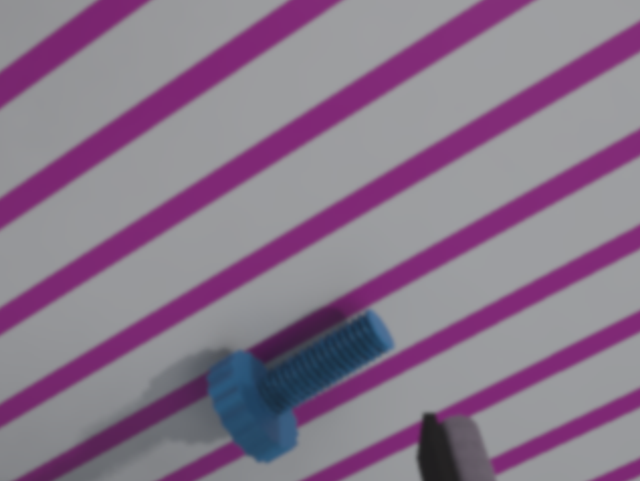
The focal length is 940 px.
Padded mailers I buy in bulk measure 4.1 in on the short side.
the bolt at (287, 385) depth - 7.7 in
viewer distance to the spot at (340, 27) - 6.8 in
